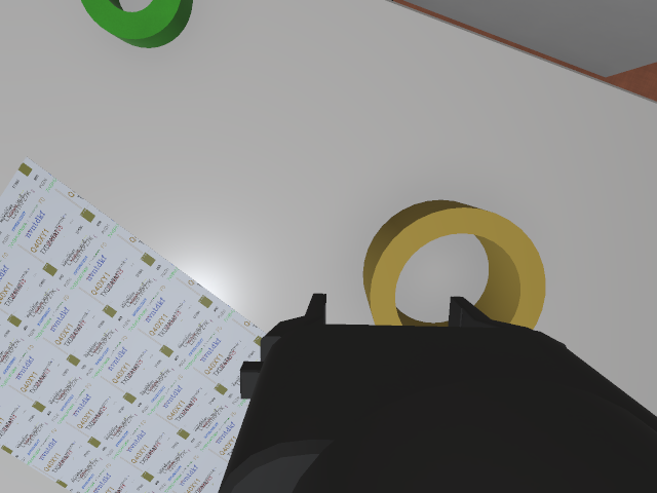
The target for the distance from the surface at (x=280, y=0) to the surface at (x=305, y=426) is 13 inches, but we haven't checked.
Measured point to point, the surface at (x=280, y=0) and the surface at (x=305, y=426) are 10.3 inches apart.
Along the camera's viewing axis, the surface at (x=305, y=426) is 2.5 inches out.
